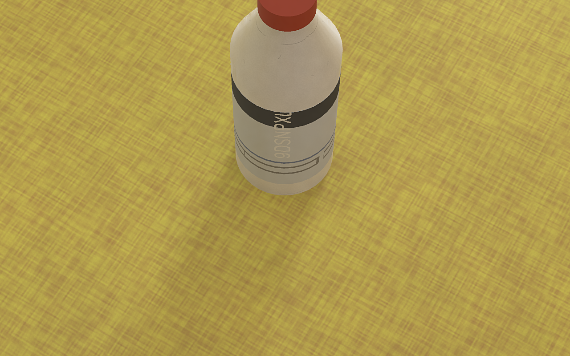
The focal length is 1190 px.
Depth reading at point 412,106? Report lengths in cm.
75.5
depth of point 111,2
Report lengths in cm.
79
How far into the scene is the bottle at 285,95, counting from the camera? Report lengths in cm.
62.3
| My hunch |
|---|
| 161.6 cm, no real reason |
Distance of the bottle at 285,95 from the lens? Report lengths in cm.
62.3
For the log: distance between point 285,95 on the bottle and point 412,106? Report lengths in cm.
15.5
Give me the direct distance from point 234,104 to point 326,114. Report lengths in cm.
5.3
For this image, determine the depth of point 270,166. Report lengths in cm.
69.4
